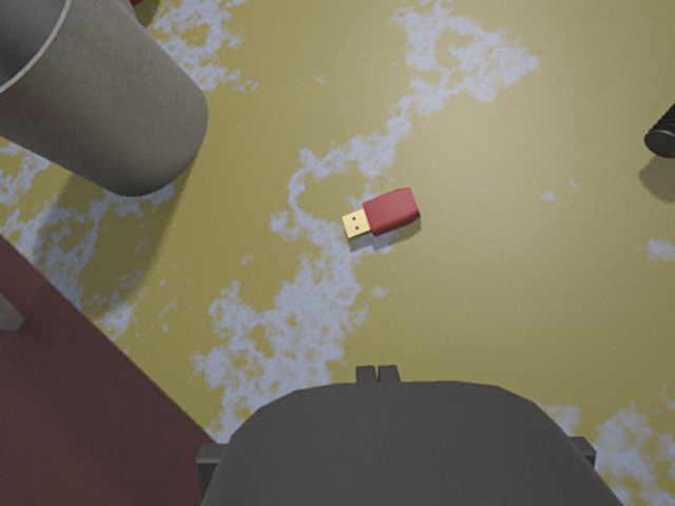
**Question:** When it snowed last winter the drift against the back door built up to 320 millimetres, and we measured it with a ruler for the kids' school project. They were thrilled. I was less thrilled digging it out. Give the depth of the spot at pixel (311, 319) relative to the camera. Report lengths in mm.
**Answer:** 207 millimetres.

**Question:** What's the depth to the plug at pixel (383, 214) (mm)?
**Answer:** 199 millimetres.

